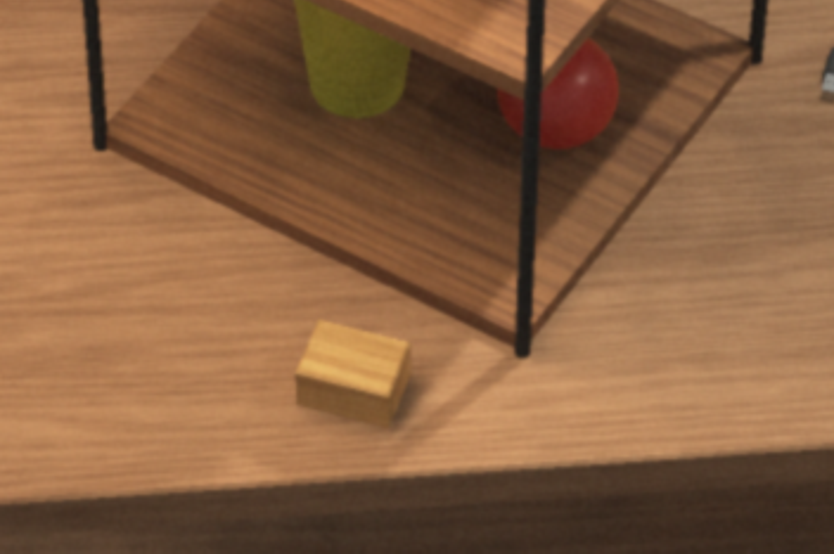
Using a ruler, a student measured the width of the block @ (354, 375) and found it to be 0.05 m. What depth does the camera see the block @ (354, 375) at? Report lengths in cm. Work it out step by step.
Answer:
True size = 5.0 cm (from the question)
Edges: (302, 361), (403, 386)
Size in pixels = √((403 − 302)² + (386 − 361)²) = 104 px
Focal length ≈ 4060 px
Distance from the camera = focal length × true size / size in pixels = 4060 × 5.0 / 104 = 195.2 cm
